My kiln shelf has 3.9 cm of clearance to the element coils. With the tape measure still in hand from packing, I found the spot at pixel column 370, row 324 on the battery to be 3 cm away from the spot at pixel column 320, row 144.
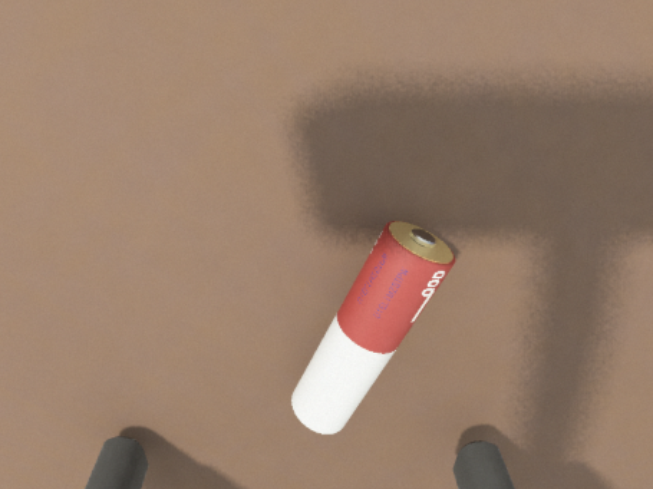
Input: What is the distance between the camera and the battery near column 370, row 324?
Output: 7 cm
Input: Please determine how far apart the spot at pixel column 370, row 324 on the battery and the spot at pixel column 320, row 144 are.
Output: 3 cm
